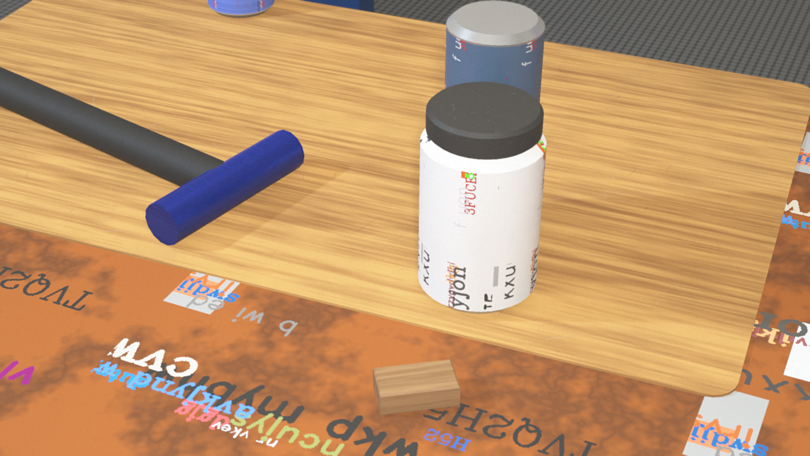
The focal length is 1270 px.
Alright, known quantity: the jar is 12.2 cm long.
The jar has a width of 6.3 cm.
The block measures 2.4 cm across.
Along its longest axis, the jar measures 12.2 cm.
